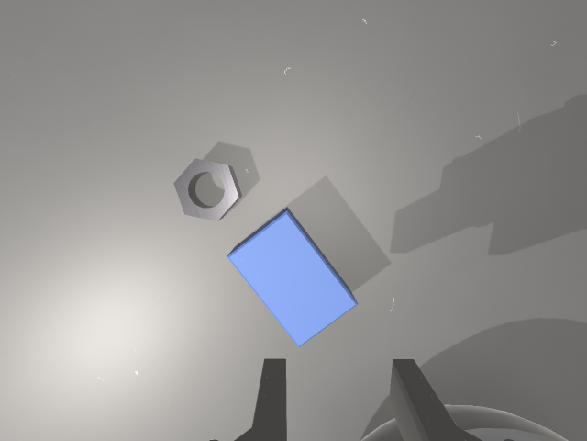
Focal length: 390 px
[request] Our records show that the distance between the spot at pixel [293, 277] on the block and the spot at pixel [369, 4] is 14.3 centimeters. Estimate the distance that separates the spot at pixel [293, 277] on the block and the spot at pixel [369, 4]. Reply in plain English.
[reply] Straight-line distance, the spot at pixel [293, 277] on the block to the spot at pixel [369, 4]: 14.3 centimeters.
